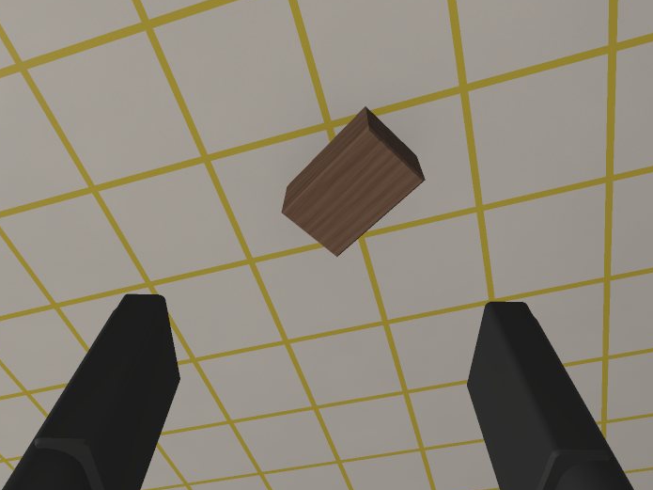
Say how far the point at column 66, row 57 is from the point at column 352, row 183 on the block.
About 0.086 metres
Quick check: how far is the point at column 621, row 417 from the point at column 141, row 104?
About 0.221 metres
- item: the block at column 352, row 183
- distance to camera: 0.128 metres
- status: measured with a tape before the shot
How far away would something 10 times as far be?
1.28 metres
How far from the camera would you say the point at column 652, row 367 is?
About 0.186 metres
